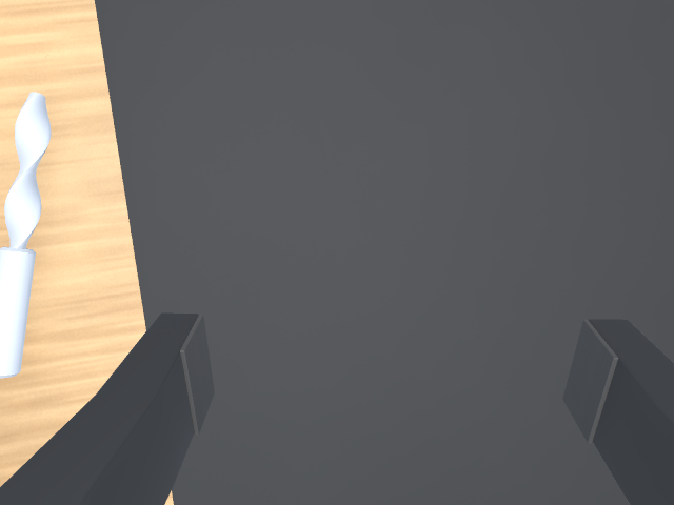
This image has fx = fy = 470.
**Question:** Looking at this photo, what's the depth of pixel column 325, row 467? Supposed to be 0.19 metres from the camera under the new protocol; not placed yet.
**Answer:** 0.198 metres

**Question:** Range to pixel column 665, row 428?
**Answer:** 0.082 metres

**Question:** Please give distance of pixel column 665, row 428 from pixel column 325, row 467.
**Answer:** 0.144 metres

